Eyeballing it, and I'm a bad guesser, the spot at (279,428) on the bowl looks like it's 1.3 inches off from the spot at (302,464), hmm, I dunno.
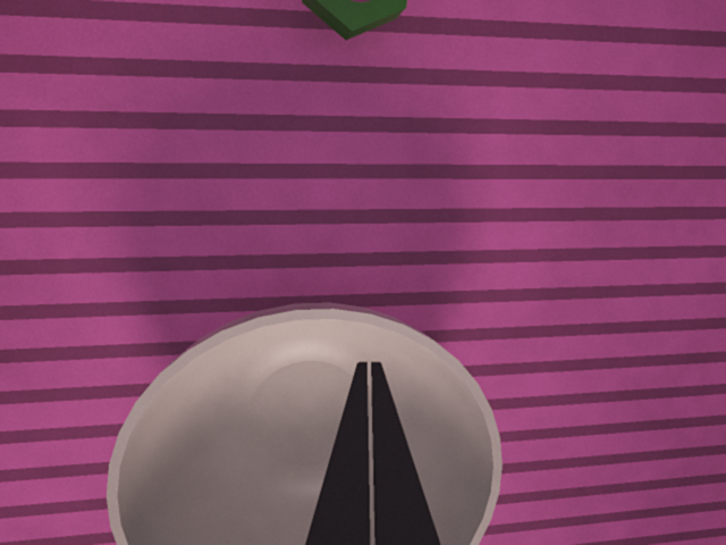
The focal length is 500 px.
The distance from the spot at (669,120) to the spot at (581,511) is 7.1 inches.
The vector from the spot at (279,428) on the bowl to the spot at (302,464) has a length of 0.8 inches.
